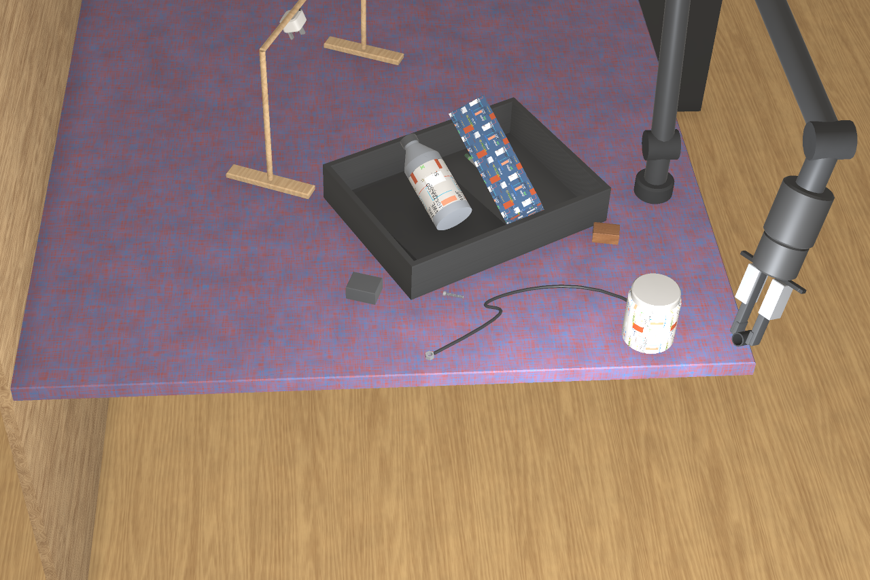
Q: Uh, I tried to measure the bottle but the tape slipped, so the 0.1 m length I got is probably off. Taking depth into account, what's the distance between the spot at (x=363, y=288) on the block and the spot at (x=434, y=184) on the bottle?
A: 0.22 m.
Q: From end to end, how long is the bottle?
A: 0.18 m.
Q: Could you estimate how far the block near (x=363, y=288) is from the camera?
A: 2.34 m.
